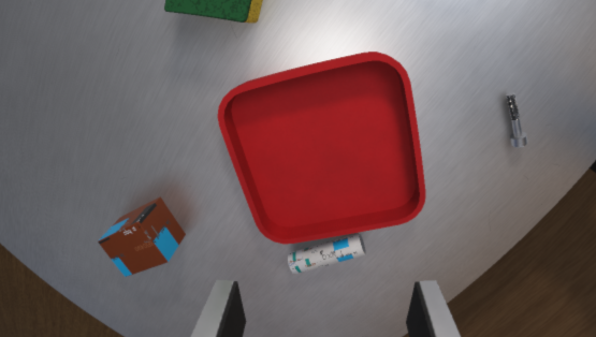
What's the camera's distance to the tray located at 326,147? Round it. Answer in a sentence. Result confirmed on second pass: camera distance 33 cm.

The camera is separated from the tray located at 326,147 by 33 cm.

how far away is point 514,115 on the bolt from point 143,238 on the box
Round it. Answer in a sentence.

Measured in 3D, the distance from point 143,238 on the box to point 514,115 on the bolt is 41 cm.

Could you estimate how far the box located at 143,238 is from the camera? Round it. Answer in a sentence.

Measured from the camera, the box located at 143,238 is 34 cm away.

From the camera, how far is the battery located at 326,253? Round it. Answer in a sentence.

The battery located at 326,253 has a depth from the camera of 36 cm.

